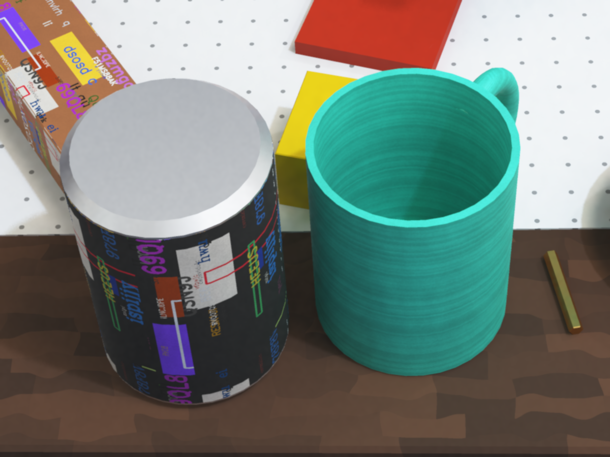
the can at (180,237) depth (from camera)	50.9 centimetres
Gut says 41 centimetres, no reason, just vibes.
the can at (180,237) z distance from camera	50.9 centimetres
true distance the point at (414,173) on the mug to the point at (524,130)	8.2 centimetres
